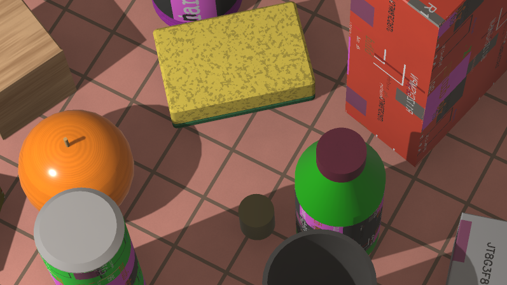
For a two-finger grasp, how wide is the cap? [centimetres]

approx. 2.3 centimetres

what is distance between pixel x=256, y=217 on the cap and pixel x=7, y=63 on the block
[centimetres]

approx. 19.4 centimetres

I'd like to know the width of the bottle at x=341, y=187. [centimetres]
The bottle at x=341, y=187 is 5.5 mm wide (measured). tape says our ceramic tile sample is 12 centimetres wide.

I think there's been a mix-up: it looks like 5.5 centimetres, not 5.5 mm.

